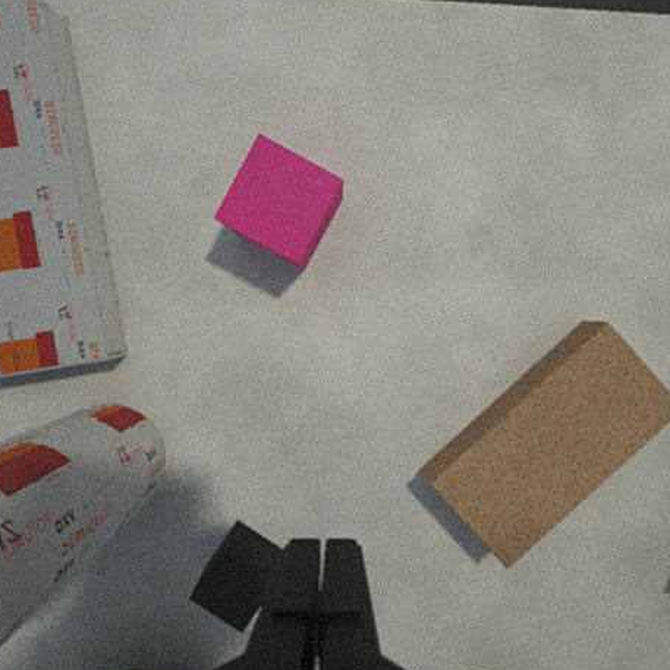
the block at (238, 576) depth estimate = 22 cm
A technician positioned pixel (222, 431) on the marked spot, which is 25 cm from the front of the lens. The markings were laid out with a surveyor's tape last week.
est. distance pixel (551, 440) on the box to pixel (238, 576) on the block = 15 cm
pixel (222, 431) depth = 25 cm
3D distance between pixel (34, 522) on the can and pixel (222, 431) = 11 cm
